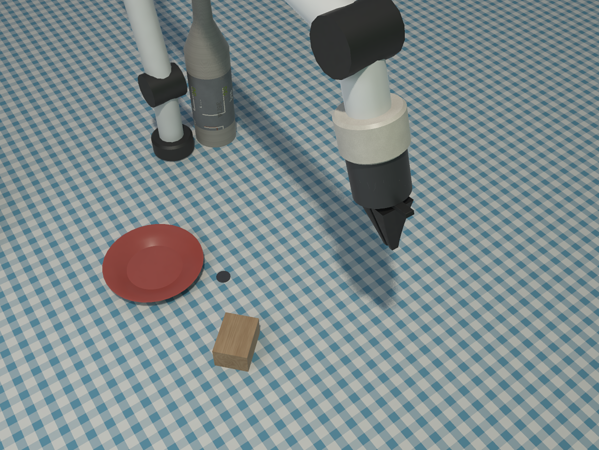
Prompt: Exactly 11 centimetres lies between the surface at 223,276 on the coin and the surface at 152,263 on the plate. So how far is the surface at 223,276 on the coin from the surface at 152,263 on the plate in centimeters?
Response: 11 centimetres.

